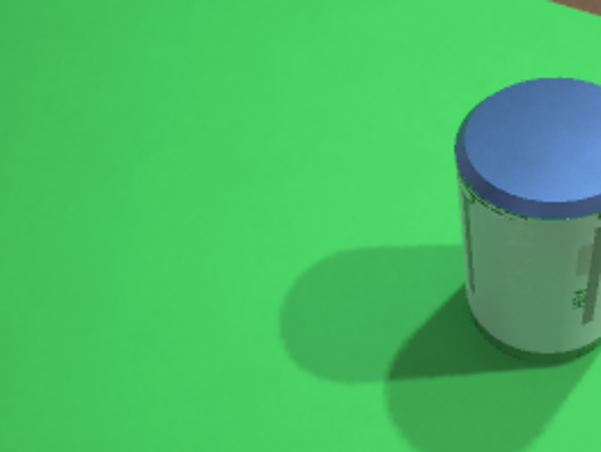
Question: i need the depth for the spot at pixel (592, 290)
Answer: 27 cm

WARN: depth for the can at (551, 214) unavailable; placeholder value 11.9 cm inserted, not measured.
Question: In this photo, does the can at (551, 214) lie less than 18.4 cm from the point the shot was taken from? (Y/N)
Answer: N

